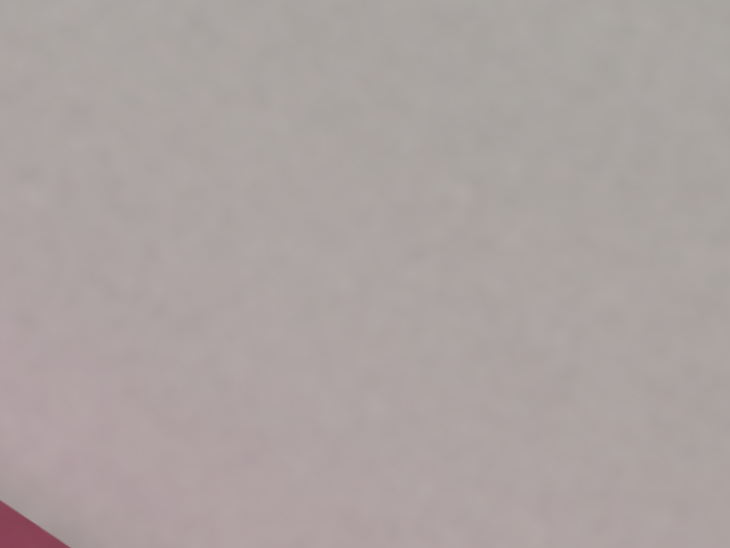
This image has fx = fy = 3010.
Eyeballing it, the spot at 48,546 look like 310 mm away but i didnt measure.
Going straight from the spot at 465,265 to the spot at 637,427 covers 23 mm.
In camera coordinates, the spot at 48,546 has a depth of 411 mm.
